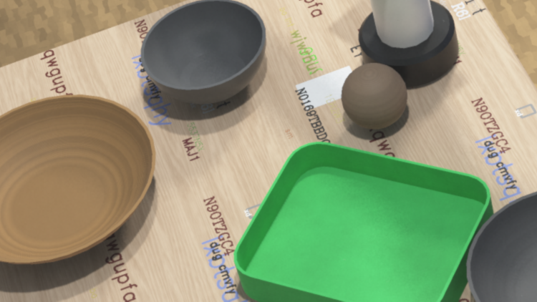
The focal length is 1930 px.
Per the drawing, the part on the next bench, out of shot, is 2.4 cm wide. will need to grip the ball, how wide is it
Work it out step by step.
Depth ≈ 164.0 cm
Opposite edges: (350, 72), (396, 119)
Size in pixels = √((396 − 350)² + (119 − 72)²) = 66 px
Physical size = depth × size in pixels / focal length = 164.0 × 66 / 1930 = 5.6 cm
